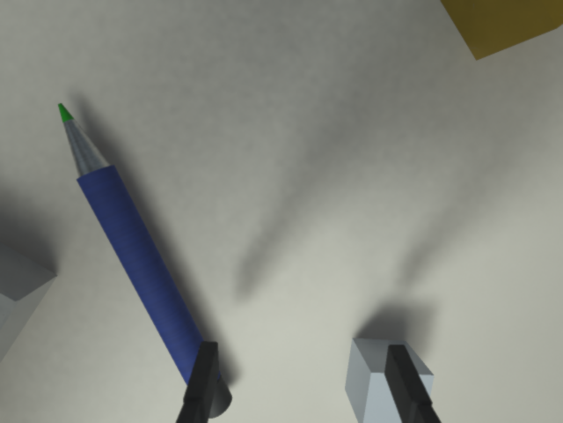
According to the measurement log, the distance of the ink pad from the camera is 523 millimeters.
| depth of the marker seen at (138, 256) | 135 millimeters. |
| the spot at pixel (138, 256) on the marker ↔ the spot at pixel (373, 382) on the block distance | 104 millimeters. |
